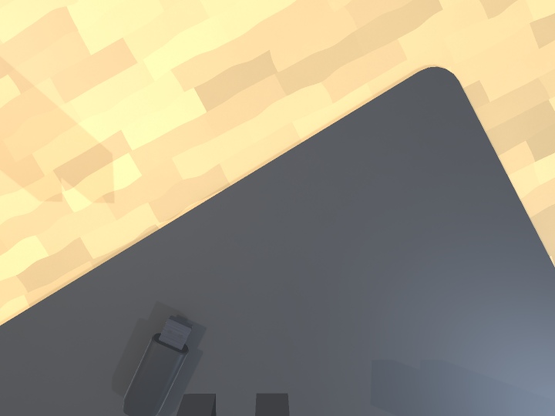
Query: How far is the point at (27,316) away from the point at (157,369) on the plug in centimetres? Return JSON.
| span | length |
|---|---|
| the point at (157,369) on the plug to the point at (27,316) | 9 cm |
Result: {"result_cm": 9}
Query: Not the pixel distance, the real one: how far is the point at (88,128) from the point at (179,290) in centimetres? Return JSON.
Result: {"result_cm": 11}
